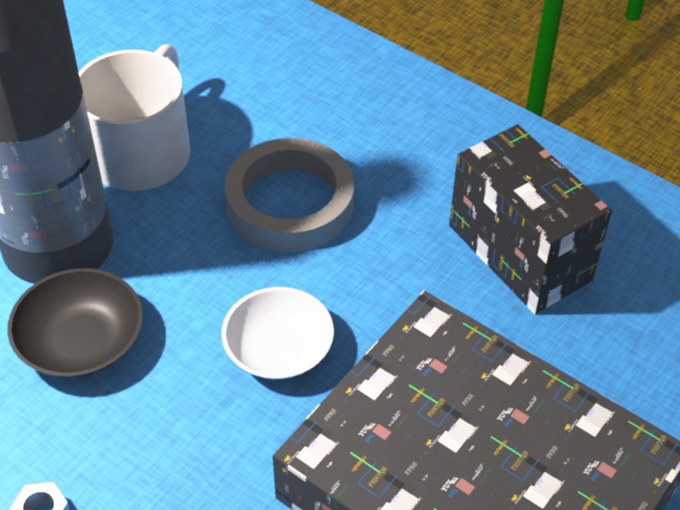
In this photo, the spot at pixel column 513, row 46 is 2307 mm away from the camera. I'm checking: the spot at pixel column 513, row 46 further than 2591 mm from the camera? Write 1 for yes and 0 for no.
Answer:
0
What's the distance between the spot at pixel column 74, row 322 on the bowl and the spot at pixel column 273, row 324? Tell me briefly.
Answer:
165 mm
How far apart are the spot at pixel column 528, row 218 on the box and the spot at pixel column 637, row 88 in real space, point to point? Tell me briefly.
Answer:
Straight line: 1376 mm.
